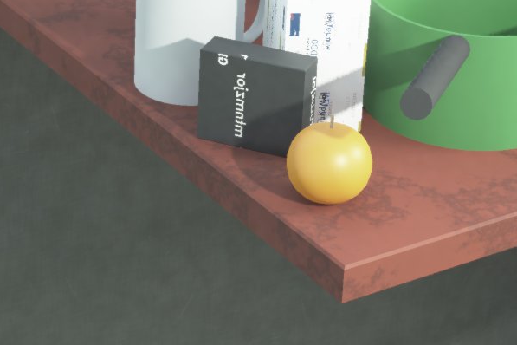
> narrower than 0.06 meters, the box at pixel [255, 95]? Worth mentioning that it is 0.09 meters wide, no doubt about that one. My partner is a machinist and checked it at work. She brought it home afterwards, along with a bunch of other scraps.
no
